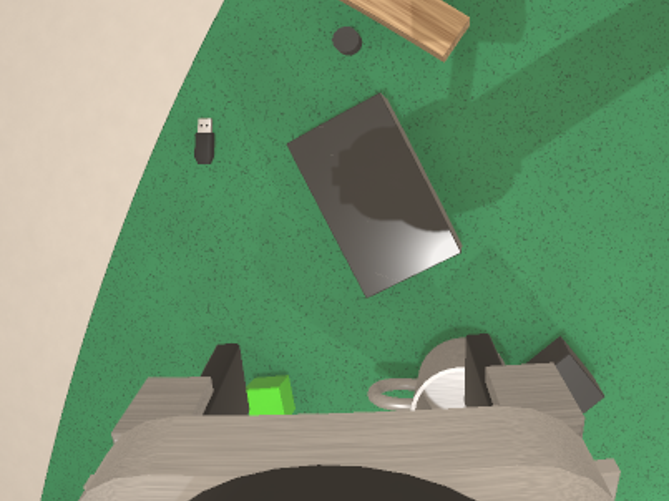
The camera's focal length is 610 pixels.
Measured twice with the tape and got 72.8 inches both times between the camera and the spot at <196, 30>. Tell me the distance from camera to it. 72.8 inches.
